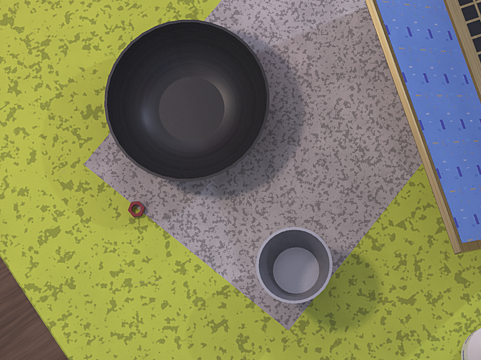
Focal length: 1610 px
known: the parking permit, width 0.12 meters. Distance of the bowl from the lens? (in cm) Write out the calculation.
Actual size: about 18.1 cm
Endpoints: (104, 100), (269, 100)
Apparent size = 269 - 104 = 165 px
Depth = focal length * actual size / apparent size = 1610 * 18.1 / 165 = 176.6 cm
